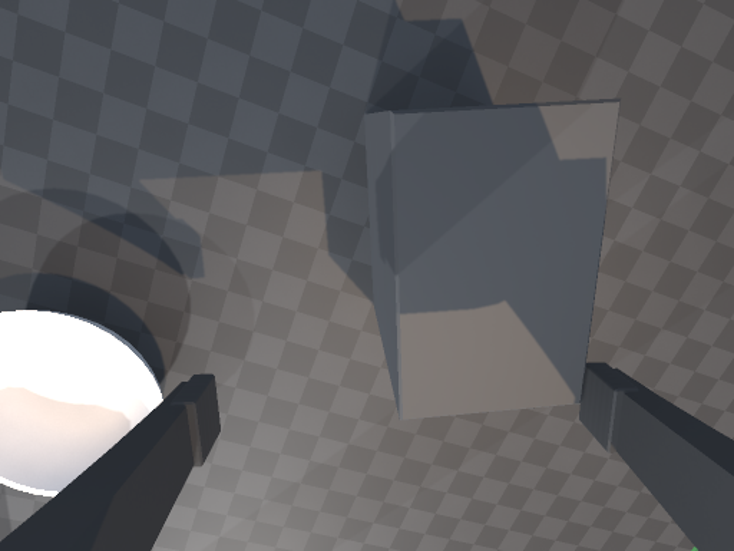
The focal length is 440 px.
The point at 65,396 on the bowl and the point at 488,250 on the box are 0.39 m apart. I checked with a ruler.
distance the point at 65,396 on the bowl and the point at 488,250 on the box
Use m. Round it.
0.39

